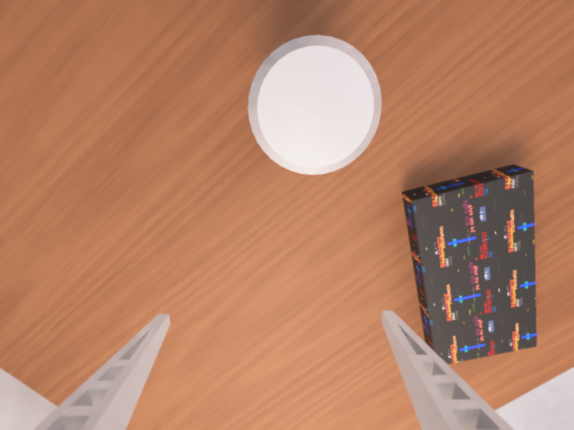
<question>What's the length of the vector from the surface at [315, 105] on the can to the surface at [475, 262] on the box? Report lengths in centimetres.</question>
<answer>21.8</answer>
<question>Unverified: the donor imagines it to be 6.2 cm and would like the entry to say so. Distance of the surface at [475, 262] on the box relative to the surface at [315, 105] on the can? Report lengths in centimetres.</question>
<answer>21.8</answer>
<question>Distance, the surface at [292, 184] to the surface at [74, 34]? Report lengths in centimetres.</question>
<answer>19</answer>
